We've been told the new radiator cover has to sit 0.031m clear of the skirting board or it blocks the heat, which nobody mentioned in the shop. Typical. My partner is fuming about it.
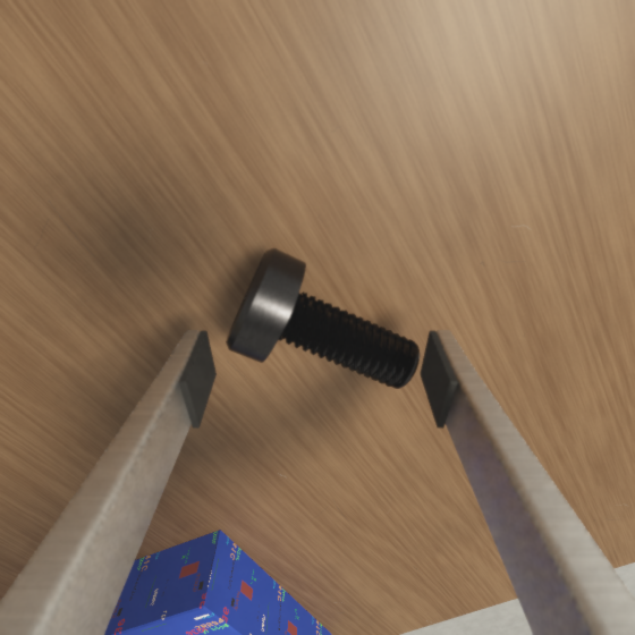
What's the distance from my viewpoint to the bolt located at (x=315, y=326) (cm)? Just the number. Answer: 12.3
